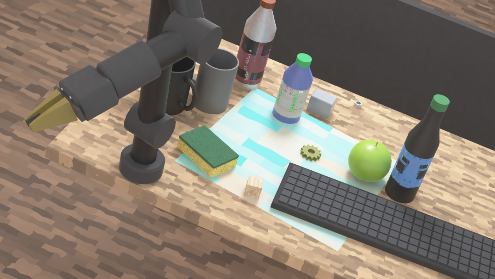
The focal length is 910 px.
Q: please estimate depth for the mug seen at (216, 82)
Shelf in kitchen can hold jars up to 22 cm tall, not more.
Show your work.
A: True size ≈ 13.1 cm
Edges: (204, 112), (221, 49)
Size in the image = sqrt((221 - 204)^2 + (112 - 49)^2) = 65 px
Distance = focal length * true size / size in the image = 910 * 13.1 / 65 = 183.4 cm
